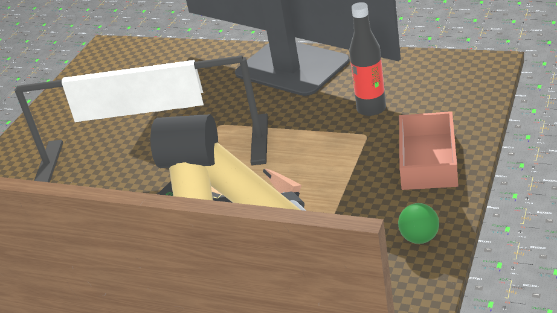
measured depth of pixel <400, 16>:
151 inches
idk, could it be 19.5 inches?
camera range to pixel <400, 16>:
151 inches
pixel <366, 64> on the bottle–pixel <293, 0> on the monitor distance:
9.7 inches
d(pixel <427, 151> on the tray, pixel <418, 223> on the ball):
10.5 inches
